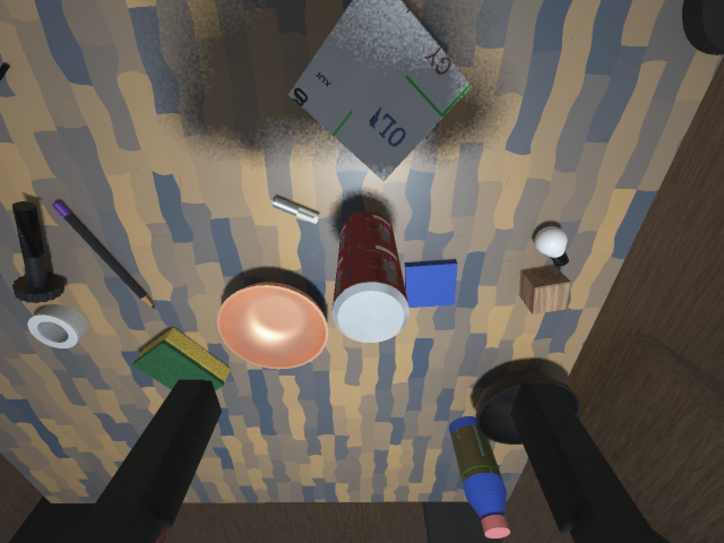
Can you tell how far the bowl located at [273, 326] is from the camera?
That's 39.6 centimetres.
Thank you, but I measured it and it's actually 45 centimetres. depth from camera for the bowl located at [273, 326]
It's 45 centimetres away.
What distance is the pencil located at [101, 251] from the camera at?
That's 38.4 centimetres.
